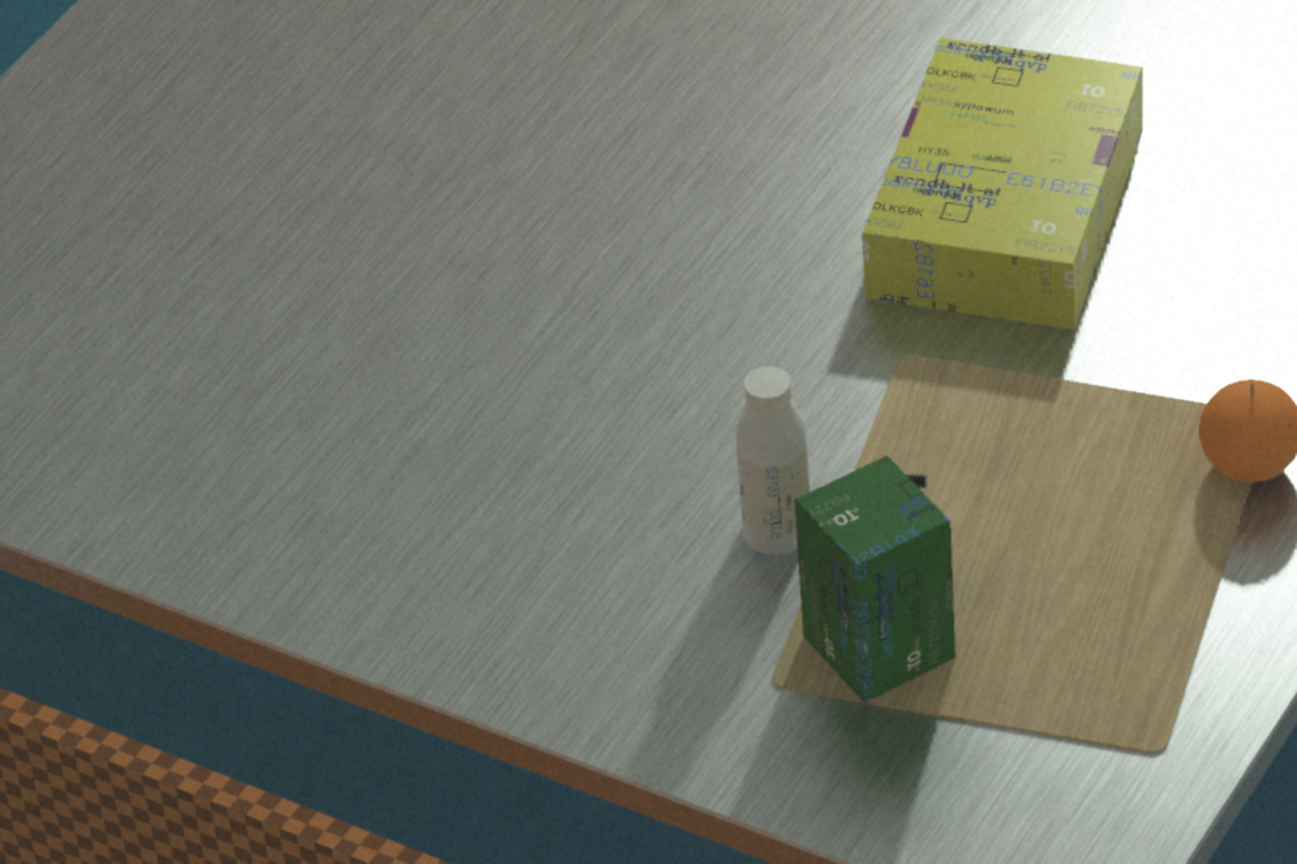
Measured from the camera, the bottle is 3.4 meters away.
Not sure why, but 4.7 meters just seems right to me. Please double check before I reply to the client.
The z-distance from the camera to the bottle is 3.4 meters.
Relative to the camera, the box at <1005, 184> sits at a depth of 3.6 meters.
